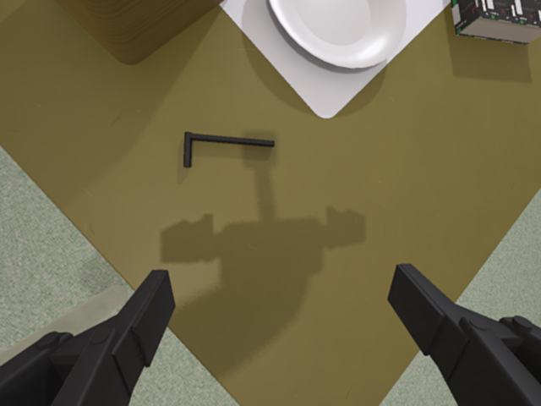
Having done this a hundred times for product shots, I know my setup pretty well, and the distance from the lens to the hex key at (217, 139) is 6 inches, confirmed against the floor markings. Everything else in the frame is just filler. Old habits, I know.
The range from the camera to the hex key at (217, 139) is 6 inches.
